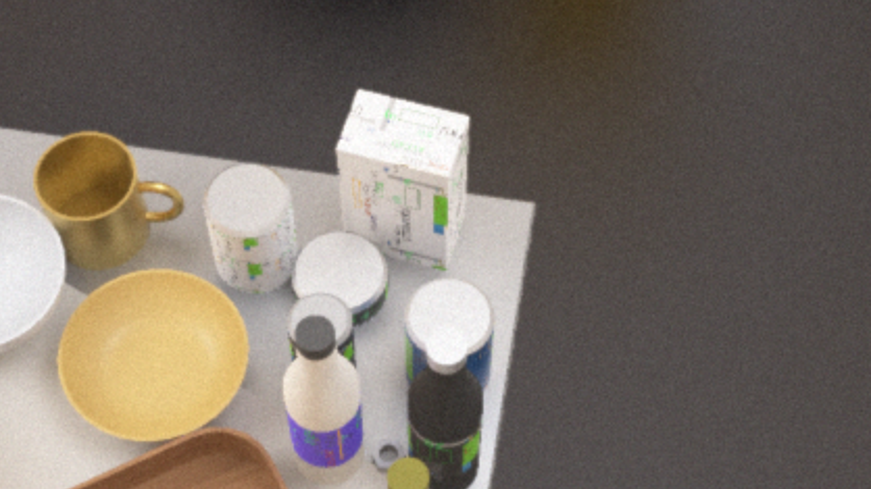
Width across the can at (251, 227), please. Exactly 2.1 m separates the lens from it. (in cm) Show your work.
Depth = 210.0 cm (from the question)
Edge pixels: (211, 233), (292, 223)
Span in pixels = sqrt((292 - 211)^2 + (233 - 223)^2) = 82 px
Focal length ≈ 1820 px
True span = depth * span in pixels / focal length = 210.0 * 82 / 1820 = 9.5 cm
